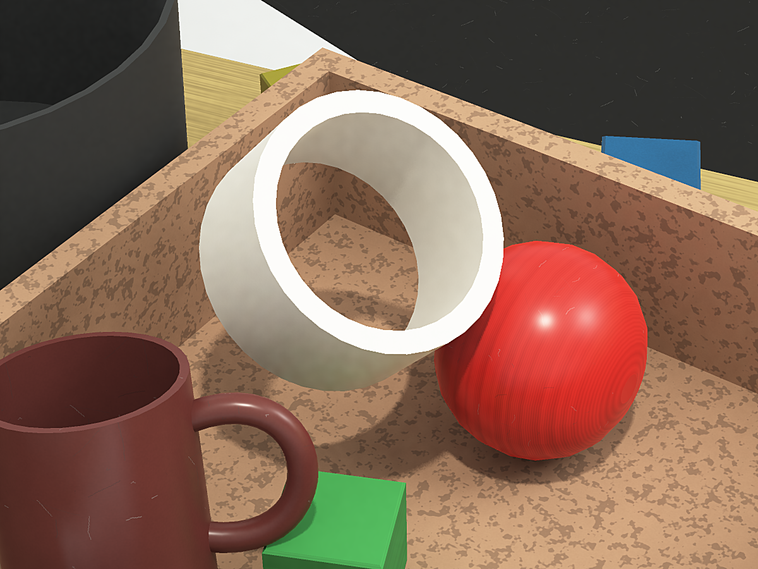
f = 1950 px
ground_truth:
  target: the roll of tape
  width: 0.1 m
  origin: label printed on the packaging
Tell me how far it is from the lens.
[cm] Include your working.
True size ~ 10.0 cm (given)
Endpoints: (237, 344), (466, 145)
Size in the image = sqrt((466 - 237)**2 + (344 - 145)**2) = 303 px
Depth = focal length * true size / size in the image = 1950 * 10.0 / 303 = 64.4 cm
